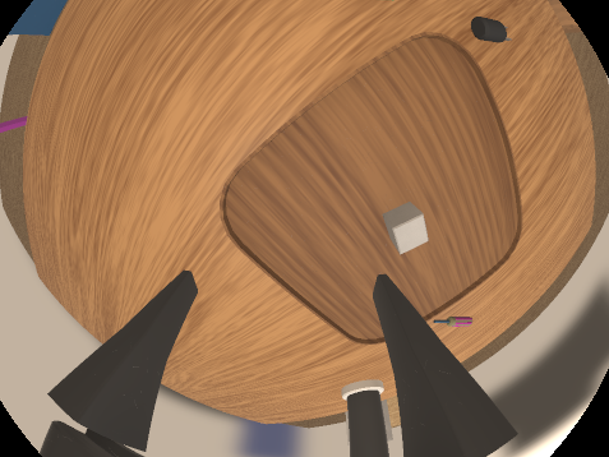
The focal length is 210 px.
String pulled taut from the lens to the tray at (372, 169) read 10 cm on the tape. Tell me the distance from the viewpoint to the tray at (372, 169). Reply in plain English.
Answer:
According to the information above, 10 cm.
